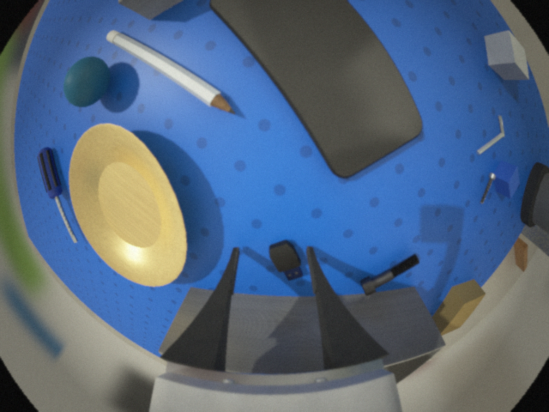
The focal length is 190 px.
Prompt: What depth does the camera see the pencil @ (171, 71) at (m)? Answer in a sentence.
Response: Relative to the camera, the pencil @ (171, 71) sits at a depth of 0.084 m.

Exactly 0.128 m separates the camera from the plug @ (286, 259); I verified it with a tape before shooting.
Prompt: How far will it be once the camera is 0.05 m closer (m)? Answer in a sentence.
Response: That comes to 0.078 m.

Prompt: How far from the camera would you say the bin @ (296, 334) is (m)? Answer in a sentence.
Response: The z-distance from the camera to the bin @ (296, 334) is 0.118 m.

